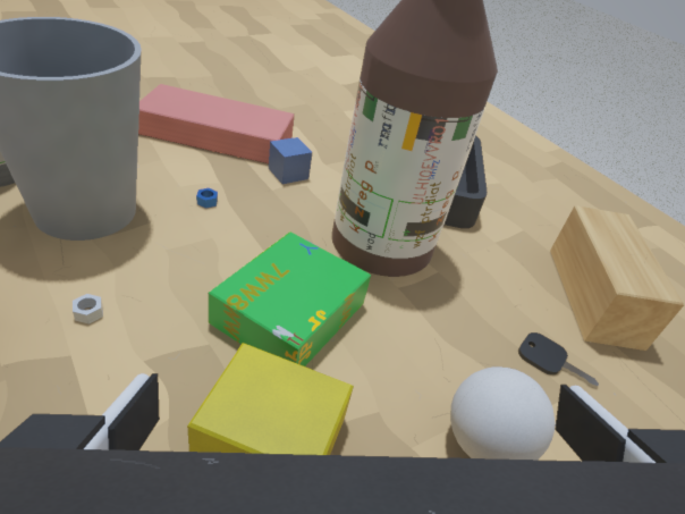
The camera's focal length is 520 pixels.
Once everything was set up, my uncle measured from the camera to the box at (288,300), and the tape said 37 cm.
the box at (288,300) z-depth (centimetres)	37
